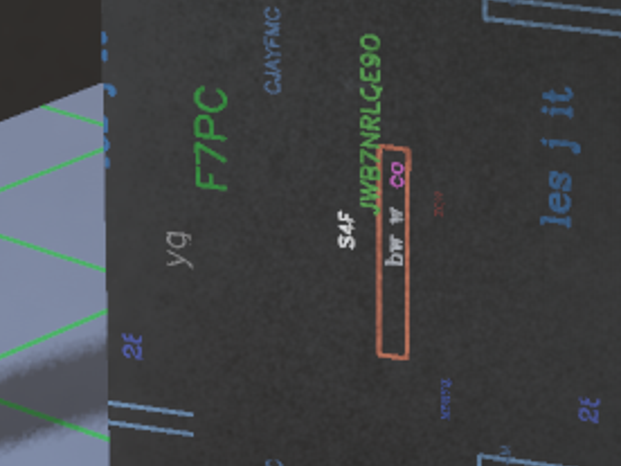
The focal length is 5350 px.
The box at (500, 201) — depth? about 0.65 metres
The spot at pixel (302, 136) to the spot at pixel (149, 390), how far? about 0.042 metres
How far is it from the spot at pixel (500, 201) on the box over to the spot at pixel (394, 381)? about 0.029 metres
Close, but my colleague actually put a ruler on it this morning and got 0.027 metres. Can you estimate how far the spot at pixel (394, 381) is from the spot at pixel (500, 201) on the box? 0.027 metres
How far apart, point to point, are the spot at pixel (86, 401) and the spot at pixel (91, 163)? about 0.091 metres
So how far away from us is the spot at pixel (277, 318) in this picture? about 0.619 metres
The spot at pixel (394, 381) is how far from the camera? about 0.617 metres
